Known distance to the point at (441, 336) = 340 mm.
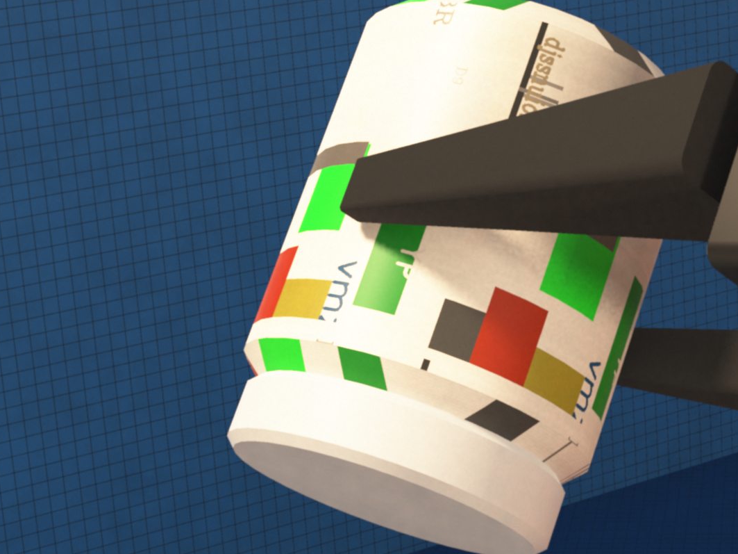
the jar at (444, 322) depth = 341 mm
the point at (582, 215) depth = 299 mm
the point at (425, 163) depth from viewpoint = 326 mm
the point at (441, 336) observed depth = 340 mm
